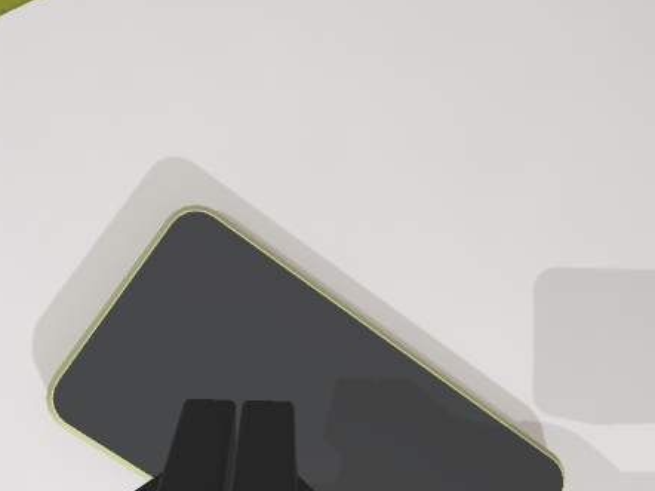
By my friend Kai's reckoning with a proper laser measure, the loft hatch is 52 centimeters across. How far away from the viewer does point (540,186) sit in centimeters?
around 19.8 centimeters
